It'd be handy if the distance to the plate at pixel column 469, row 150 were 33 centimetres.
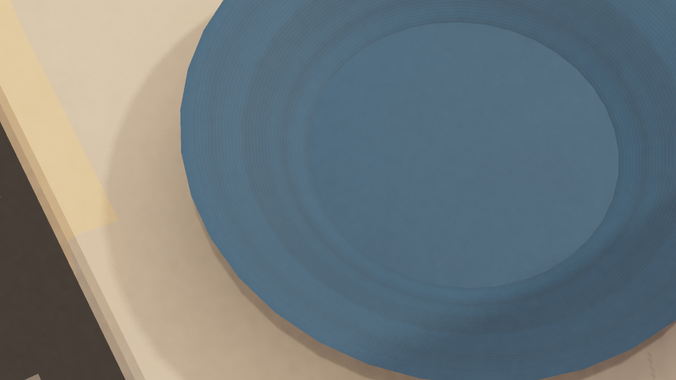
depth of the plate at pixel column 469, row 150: 39.3 centimetres.
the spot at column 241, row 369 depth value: 36.6 centimetres.
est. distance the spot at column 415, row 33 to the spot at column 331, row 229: 6.4 centimetres.
